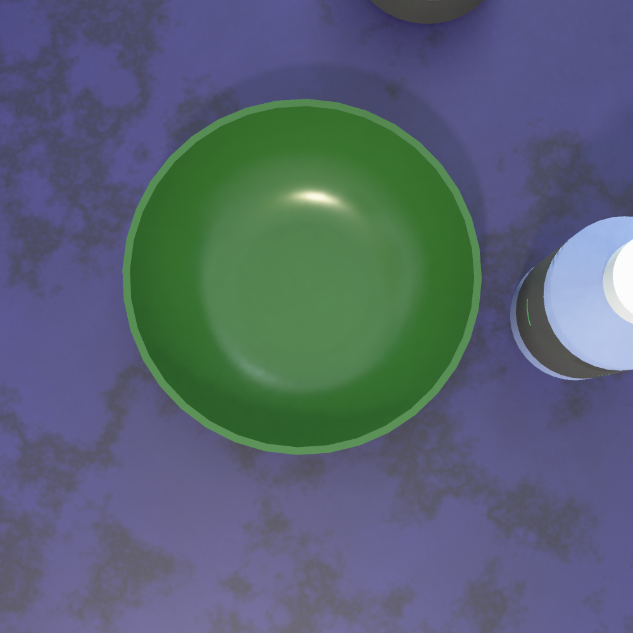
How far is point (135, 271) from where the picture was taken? 45.1 cm.
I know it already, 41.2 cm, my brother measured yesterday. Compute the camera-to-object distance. 41.2 cm.
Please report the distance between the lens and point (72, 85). 45.7 cm.
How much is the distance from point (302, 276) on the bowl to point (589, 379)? 12.1 cm.
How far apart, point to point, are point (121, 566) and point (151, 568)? 1.2 cm.
